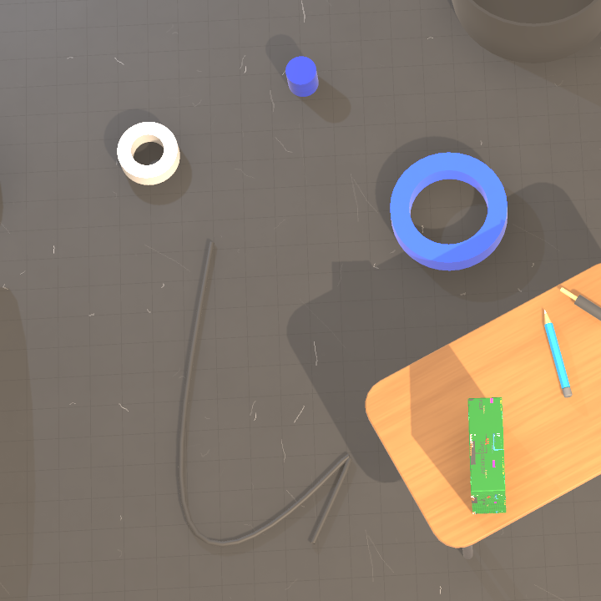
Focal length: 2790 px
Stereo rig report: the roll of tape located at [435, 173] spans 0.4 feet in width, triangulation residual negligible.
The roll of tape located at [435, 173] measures 0.4 feet across.
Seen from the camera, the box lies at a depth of 8.7 feet.
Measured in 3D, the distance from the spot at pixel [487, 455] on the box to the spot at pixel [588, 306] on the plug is 0.7 feet.
